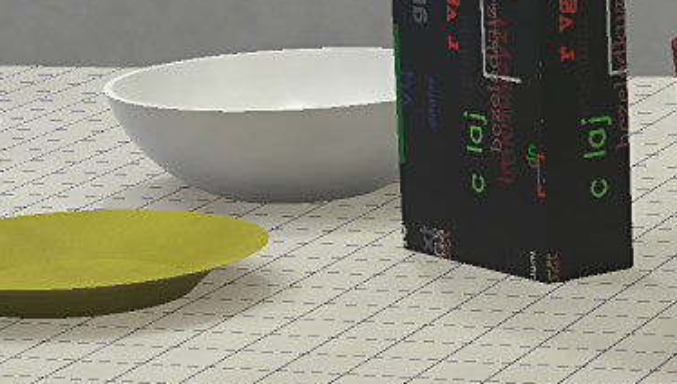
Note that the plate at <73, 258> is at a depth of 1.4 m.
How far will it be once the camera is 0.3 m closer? 1.1 m
